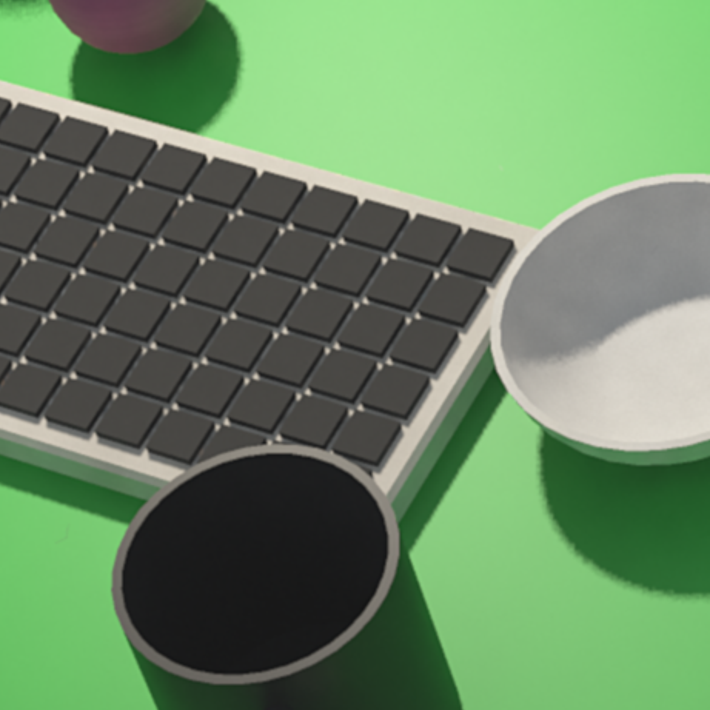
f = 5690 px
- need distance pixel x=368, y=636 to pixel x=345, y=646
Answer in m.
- About 0.01 m.
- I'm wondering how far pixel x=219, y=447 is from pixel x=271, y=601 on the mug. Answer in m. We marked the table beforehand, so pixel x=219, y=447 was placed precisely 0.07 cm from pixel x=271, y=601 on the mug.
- 0.07 cm can't be right. It looks like about 0.07 m.
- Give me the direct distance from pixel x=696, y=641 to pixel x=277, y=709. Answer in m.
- About 0.15 m.
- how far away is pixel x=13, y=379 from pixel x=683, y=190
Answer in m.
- About 0.22 m.
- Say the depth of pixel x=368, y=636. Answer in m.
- About 1.61 m.
